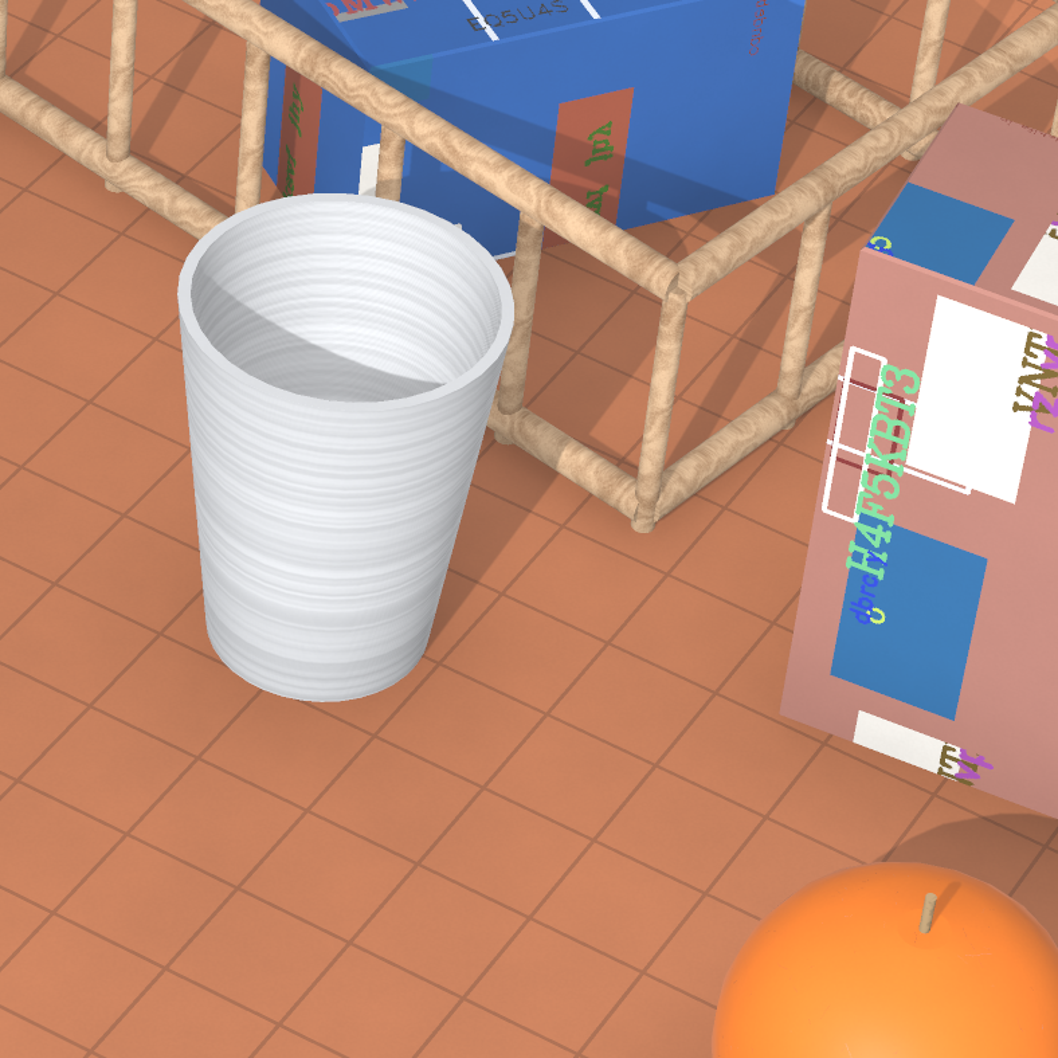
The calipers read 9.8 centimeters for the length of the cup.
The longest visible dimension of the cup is 9.8 centimeters.
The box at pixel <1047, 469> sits 96.1 centimeters from the camera.
